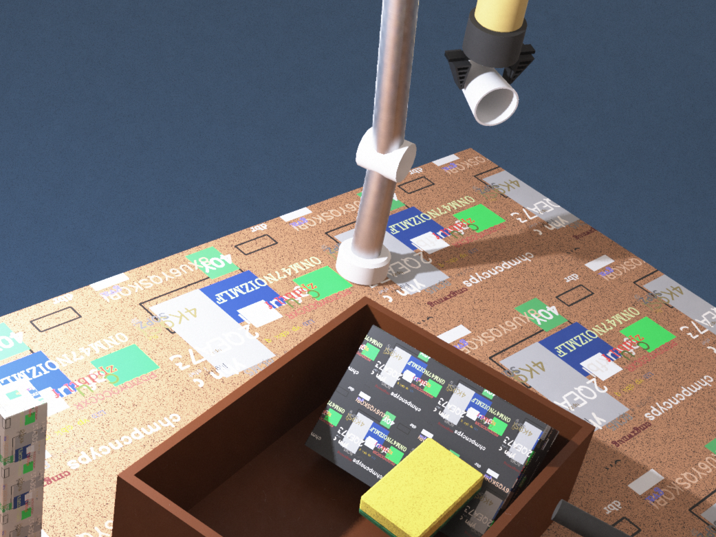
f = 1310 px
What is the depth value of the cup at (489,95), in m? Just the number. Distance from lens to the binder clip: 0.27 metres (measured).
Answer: 1.88
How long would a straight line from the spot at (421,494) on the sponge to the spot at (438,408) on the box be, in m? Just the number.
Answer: 0.11
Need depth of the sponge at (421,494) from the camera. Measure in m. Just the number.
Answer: 1.26
